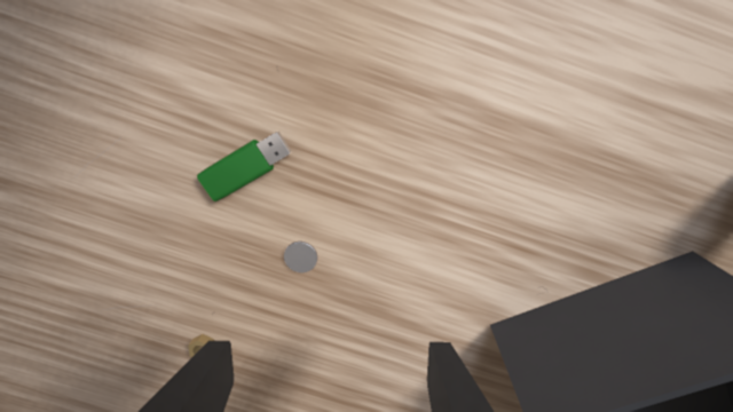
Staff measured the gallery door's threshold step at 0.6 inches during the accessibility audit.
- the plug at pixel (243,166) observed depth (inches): 7.9
